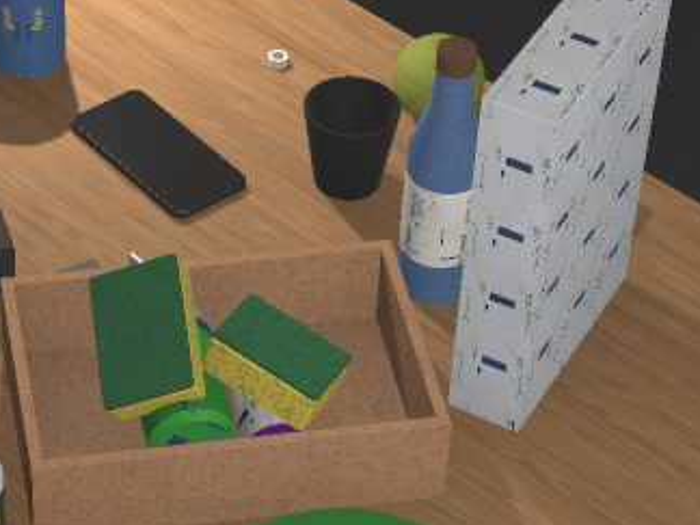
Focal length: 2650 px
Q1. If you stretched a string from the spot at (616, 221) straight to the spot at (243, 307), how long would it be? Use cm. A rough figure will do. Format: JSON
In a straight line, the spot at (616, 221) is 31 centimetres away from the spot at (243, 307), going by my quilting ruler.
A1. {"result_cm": 31}

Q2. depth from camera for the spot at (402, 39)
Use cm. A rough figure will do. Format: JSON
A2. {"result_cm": 237}

